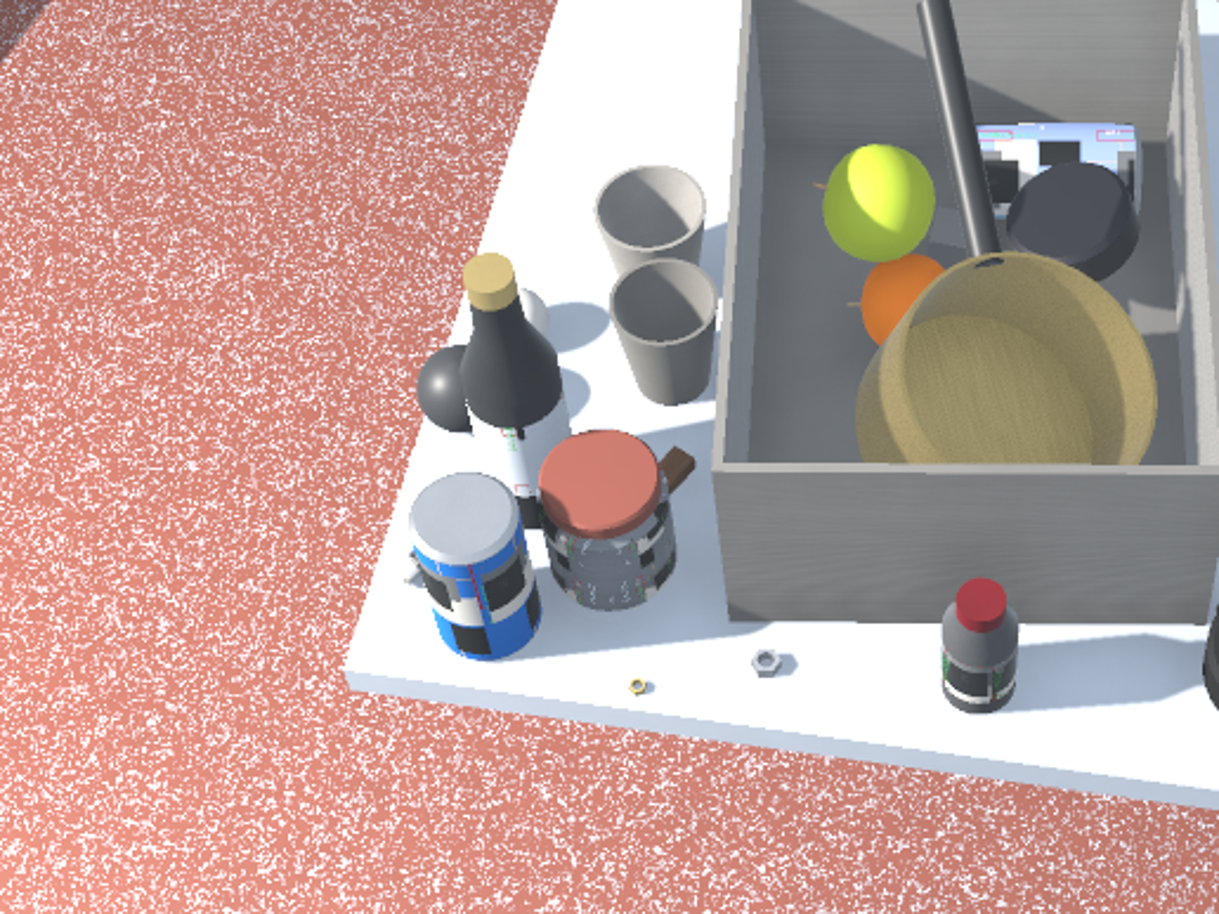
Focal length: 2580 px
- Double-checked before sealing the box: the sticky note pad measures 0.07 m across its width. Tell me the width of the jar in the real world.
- 0.08 m
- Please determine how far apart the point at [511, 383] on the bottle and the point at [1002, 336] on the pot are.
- 0.34 m
